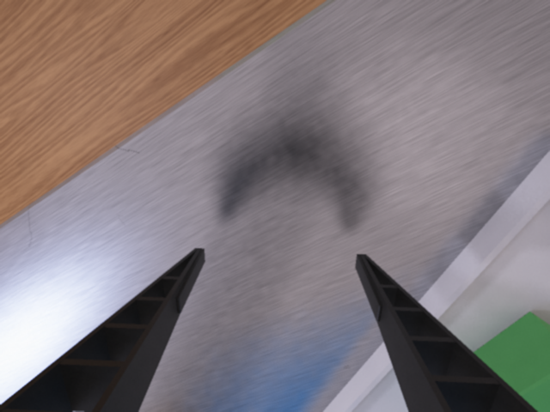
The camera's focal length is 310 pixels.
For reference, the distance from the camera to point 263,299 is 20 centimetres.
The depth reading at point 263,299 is 20 centimetres.
